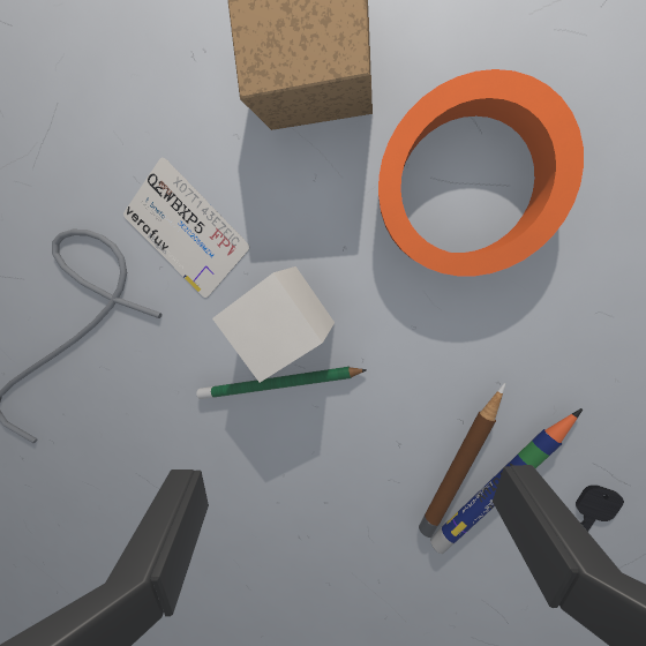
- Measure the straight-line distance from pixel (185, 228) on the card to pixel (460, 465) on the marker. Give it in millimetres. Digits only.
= 257
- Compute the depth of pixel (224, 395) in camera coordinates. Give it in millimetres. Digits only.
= 248
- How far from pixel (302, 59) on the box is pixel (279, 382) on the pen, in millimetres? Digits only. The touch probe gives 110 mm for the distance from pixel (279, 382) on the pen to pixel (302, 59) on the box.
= 110
